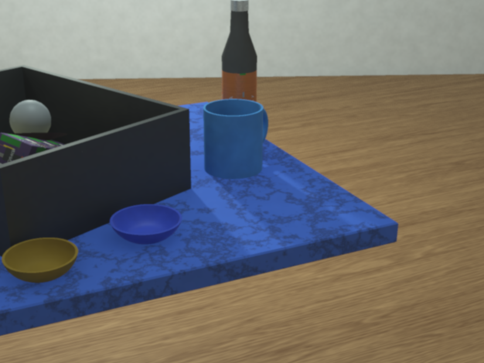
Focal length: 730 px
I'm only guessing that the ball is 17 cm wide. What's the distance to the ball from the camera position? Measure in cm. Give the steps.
Physical span ~ 5.4 cm
Edge pixels: (10, 117), (49, 115)
Span in pixels = sqrt((49 - 10)**2 + (117 - 115)**2) = 39 px
Depth = focal length * physical span / span in pixels = 730 * 5.4 / 39 = 101.1 cm
